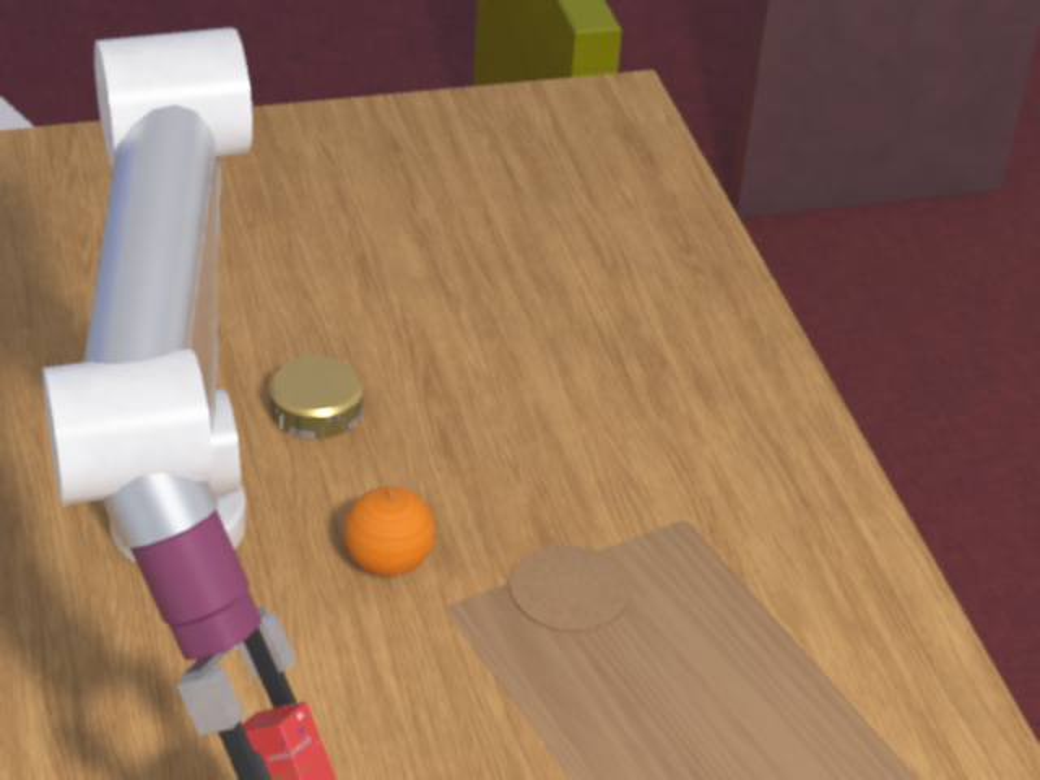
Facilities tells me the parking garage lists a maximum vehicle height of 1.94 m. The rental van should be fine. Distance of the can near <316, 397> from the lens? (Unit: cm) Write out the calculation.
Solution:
Physical size ≈ 8.3 cm
Opposite edges: (270, 398), (363, 398)
Apparent size = 363 - 270 = 93 px
Focal length ≈ 2270 px
Distance = focal length * physical size / apparent size = 2270 * 8.3 / 93 = 202.6 cm
